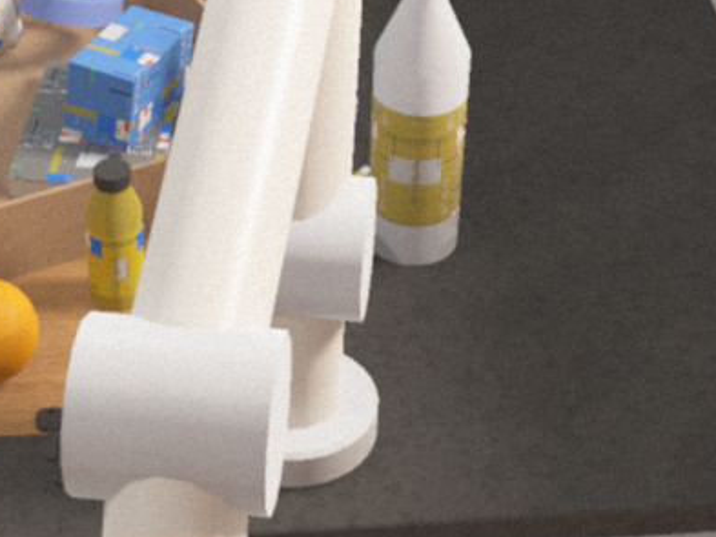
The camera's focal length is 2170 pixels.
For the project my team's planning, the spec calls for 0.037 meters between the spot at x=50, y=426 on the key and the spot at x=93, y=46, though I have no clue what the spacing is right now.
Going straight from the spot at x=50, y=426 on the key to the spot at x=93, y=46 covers 0.392 meters.
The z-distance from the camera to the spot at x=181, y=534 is 1.156 meters.
